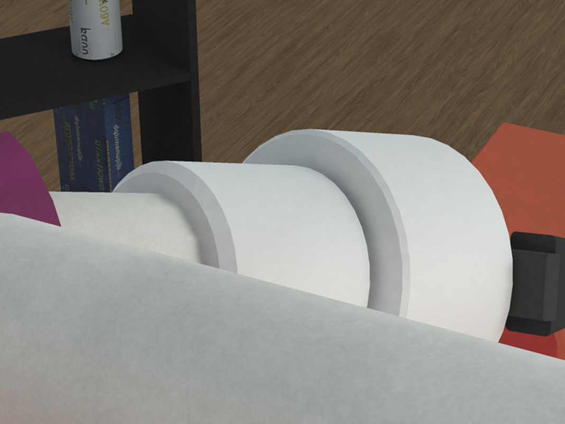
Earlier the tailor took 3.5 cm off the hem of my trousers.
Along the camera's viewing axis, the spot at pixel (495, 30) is 315 cm out.
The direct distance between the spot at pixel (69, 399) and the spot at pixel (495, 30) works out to 296 cm.
